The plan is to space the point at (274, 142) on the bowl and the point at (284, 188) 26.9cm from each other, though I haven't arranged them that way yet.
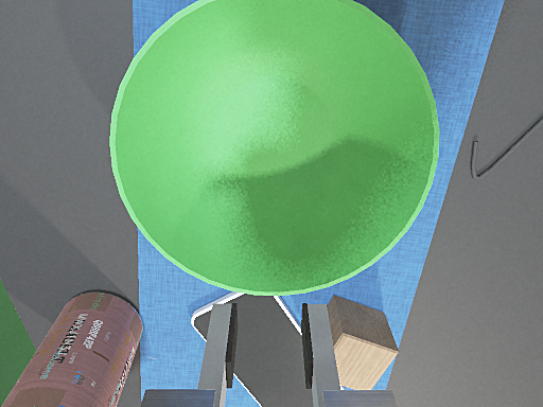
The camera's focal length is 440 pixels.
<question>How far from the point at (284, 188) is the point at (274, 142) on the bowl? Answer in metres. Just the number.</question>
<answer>0.035</answer>
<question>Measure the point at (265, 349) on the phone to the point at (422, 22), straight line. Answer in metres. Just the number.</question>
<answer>0.273</answer>
